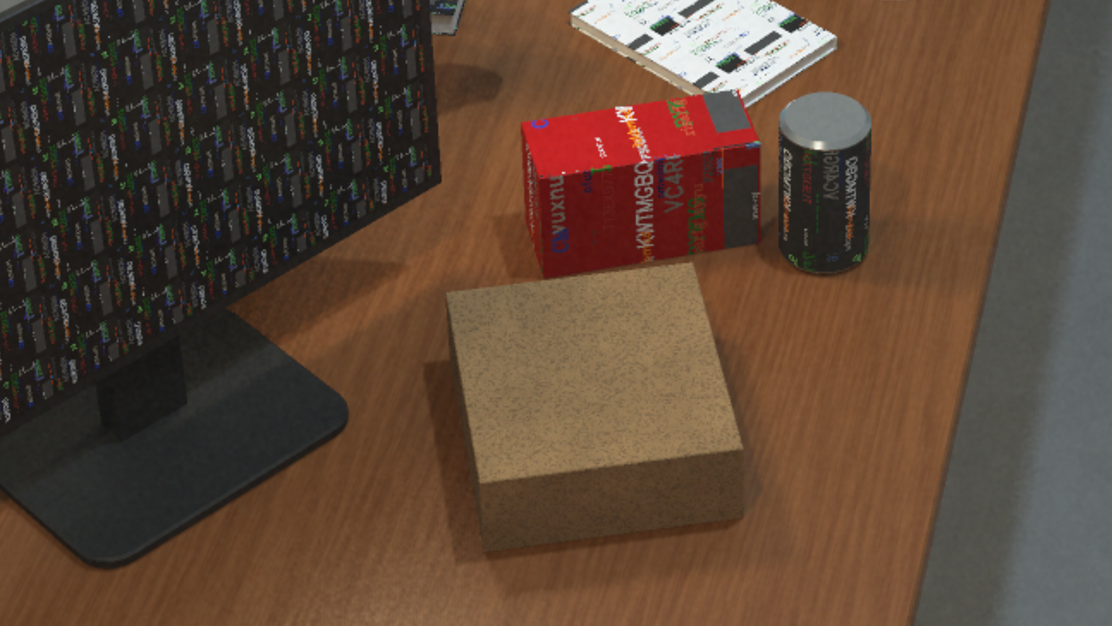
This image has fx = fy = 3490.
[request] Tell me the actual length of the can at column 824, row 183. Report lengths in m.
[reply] About 0.13 meters, I think.
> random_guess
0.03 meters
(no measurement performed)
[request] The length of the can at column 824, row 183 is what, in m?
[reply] About 0.13 meters.
